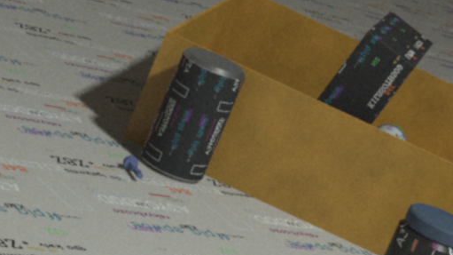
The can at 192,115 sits 1.86 m from the camera.
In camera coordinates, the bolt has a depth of 1.84 m.
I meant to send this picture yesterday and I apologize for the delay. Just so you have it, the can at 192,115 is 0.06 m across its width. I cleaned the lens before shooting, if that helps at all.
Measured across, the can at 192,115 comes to 0.06 m.
